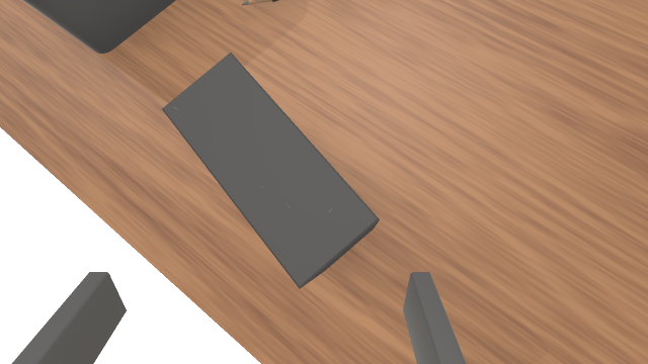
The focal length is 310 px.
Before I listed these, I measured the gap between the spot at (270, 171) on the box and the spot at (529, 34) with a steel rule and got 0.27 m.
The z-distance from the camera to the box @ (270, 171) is 0.17 m.
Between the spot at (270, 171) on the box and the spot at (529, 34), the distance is 0.27 m.
